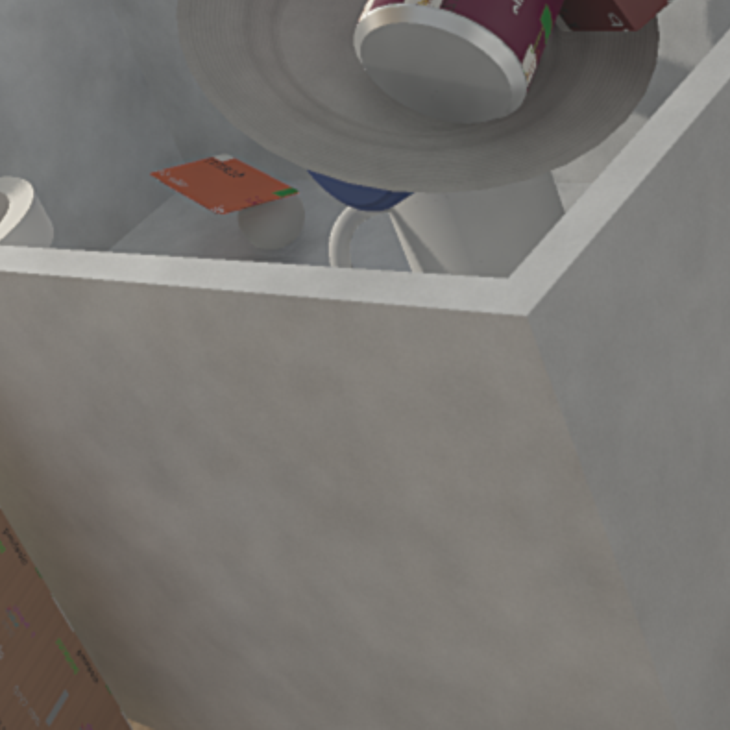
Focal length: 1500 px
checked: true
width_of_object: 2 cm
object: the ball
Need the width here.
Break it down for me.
Real size = 2.0 cm (given)
Answer: 2.0 cm
